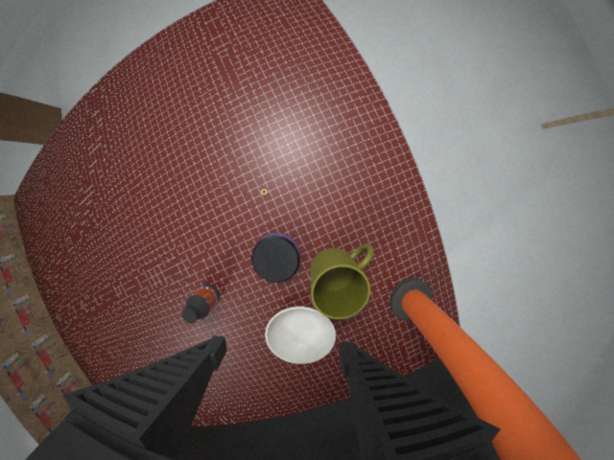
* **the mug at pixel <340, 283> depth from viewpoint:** 44.1 centimeters
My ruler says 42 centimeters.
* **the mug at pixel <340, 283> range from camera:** 42 centimeters
